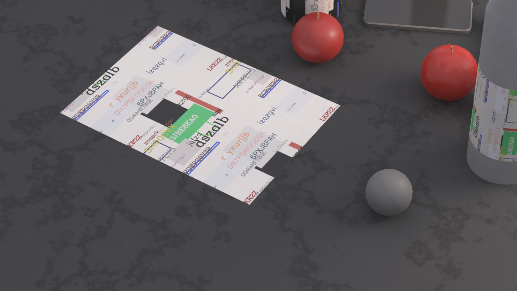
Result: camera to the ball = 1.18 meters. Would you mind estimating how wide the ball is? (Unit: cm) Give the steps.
Distance ≈ 118.0 cm (from the question)
Edge pixels: (368, 182), (409, 202)
Apparent span = √((409 − 368)² + (202 − 182)²) = 46 px
Focal length ≈ 1360 px
Physical span = distance × apparent span ÷ focal length = 118.0 × 46 ÷ 1360 = 4.0 cm
